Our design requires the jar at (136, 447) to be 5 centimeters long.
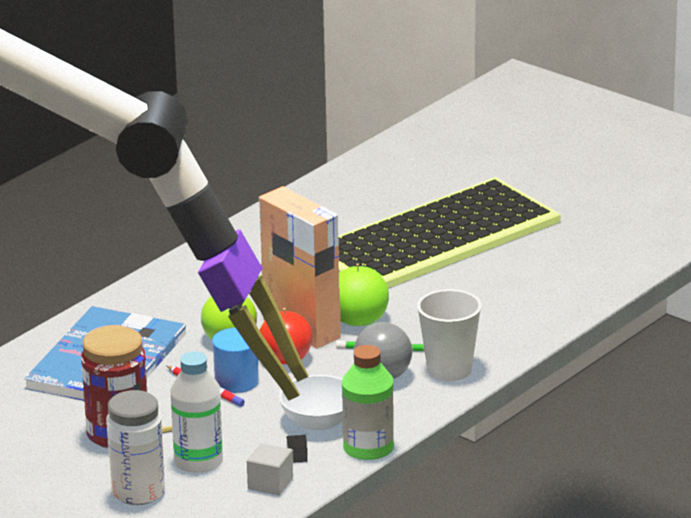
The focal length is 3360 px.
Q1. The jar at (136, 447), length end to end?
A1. about 13 centimeters

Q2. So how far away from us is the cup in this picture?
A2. about 387 centimeters

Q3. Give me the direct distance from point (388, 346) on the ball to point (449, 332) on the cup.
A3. about 7 centimeters

